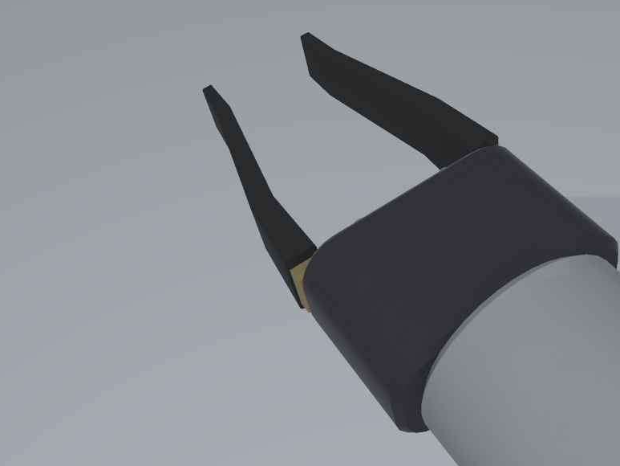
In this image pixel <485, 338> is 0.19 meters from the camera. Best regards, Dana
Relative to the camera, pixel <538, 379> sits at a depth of 0.18 meters.
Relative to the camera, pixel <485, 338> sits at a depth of 0.19 meters.
